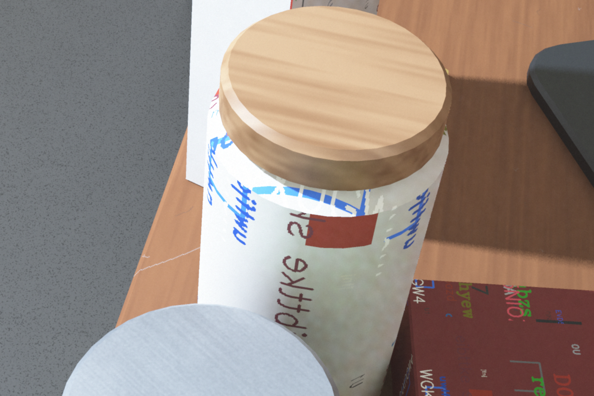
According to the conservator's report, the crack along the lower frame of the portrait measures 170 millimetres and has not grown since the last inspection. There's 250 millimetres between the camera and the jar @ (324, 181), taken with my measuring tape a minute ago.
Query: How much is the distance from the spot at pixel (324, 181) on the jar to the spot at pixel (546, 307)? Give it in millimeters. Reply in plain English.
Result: Measured point to point, the spot at pixel (324, 181) on the jar and the spot at pixel (546, 307) are 121mm apart.
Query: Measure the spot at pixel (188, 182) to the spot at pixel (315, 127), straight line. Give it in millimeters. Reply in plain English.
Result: The segment joining the spot at pixel (188, 182) and the spot at pixel (315, 127) has a length of 165mm.
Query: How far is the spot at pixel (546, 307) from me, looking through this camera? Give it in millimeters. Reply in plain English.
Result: In camera coordinates, the spot at pixel (546, 307) has a depth of 340mm.
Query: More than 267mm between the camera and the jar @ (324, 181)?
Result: no
